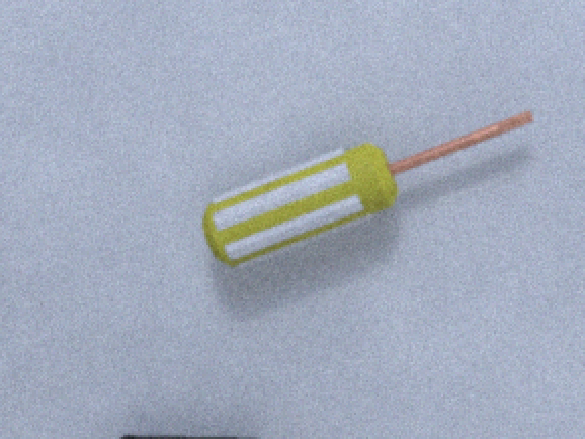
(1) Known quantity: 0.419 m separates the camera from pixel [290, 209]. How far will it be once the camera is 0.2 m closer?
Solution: 0.219 m
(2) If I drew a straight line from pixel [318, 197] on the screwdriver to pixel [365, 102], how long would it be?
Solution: Roughly 0.045 m
